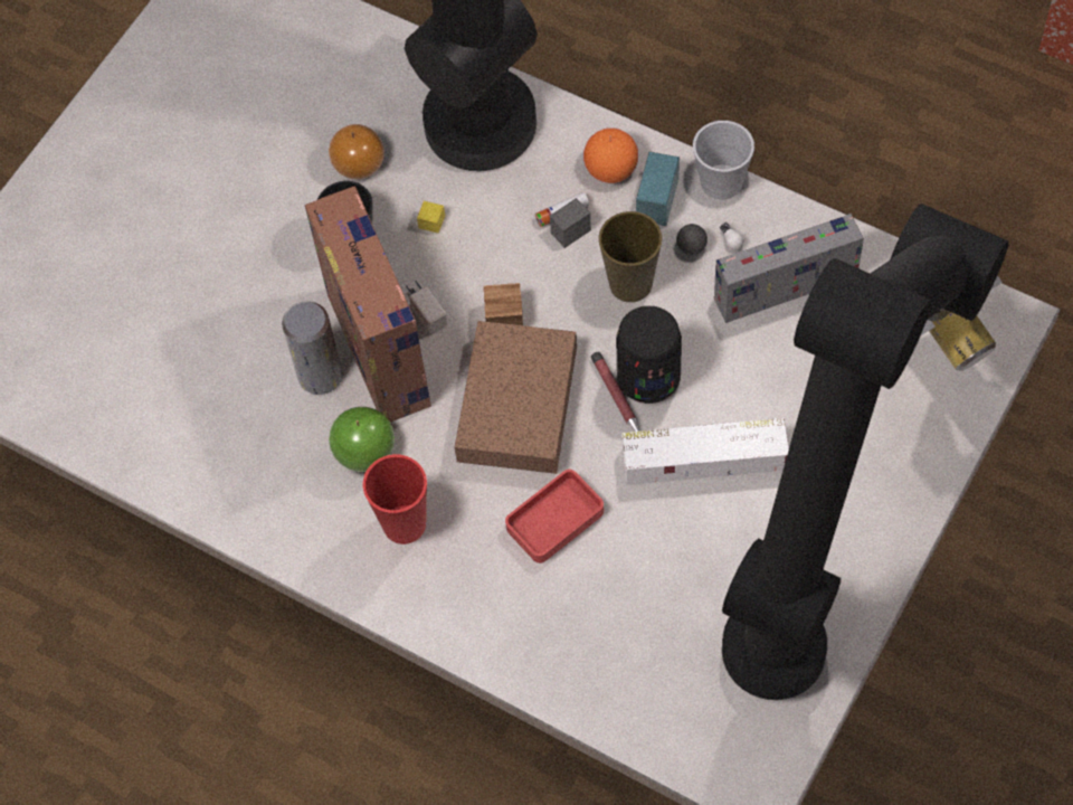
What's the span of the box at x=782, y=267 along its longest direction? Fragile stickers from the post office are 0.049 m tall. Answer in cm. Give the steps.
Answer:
Distance ≈ 254.9 cm
Opposite edges: (714, 293), (862, 242)
Size in the image = √((862 - 714)² + (293 - 242)²) = 157 px
Focal length ≈ 2220 px
Physical size = distance × size in the image / focal length = 254.9 × 157 / 2220 = 18.0 cm
